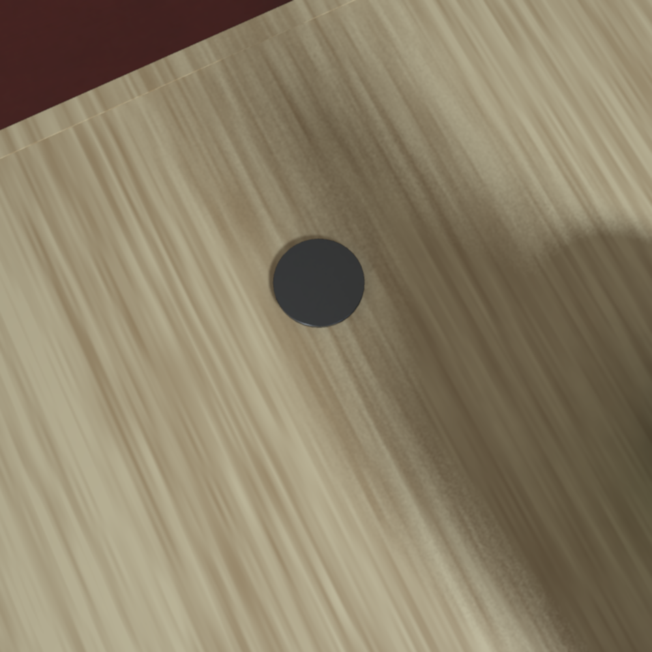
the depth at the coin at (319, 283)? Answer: 9.7 in
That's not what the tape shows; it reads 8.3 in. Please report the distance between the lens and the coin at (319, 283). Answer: 8.3 in
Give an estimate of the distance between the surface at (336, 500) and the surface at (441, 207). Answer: 3 in
